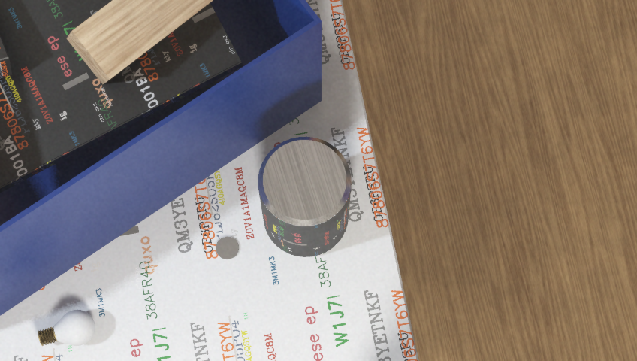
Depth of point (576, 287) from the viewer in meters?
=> roughly 1.838 m
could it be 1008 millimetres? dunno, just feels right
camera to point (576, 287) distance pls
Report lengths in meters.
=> roughly 1.838 m
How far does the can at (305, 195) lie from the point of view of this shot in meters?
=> roughly 0.97 m
